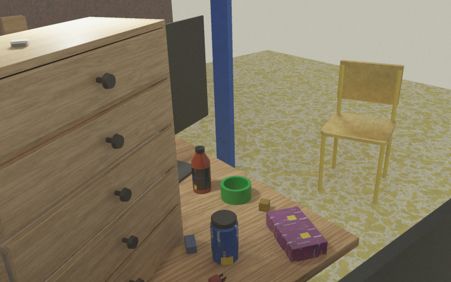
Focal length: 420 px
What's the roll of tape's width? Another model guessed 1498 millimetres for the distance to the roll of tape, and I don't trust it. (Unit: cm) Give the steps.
Distance ≈ 125.7 cm
Edges: (220, 190), (251, 190)
Span in the image = 251 − 220 = 31 px
Physical span = distance × span in the image ÷ focal length = 125.7 × 31 ÷ 420 = 9.3 cm
